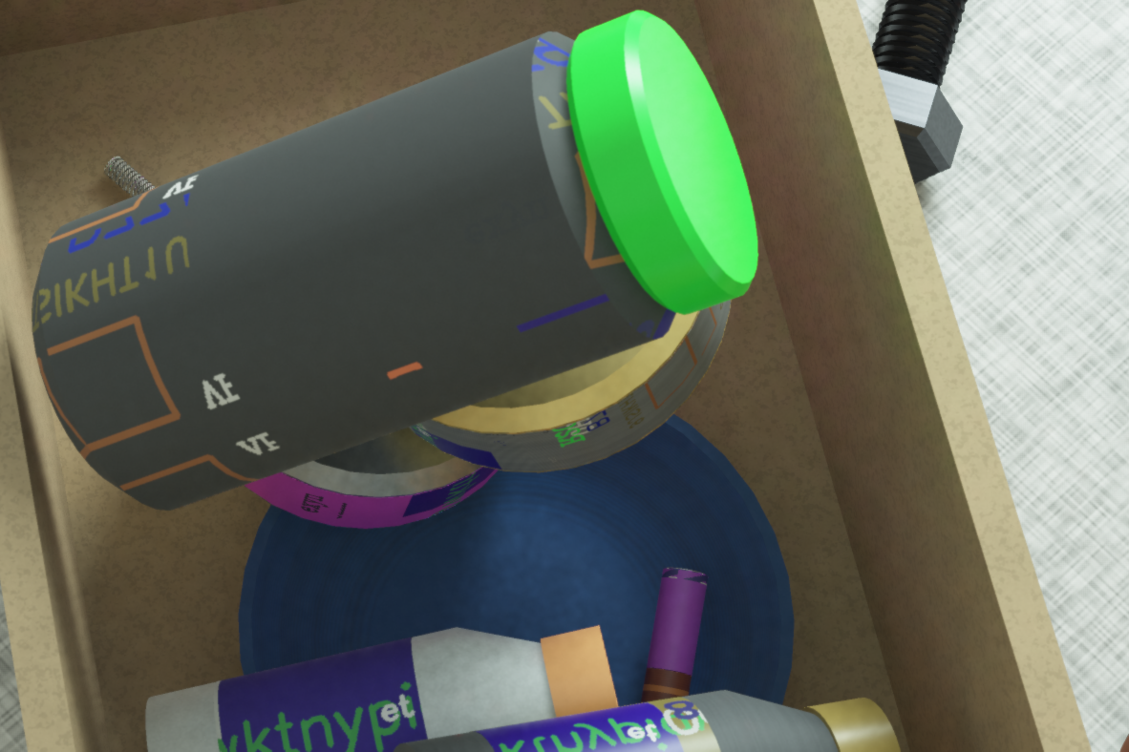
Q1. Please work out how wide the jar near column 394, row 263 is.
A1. ~2.4 inches

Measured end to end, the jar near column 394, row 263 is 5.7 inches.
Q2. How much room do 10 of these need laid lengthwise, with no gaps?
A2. 57 inches

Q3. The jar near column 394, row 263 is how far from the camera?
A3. ~22.2 inches

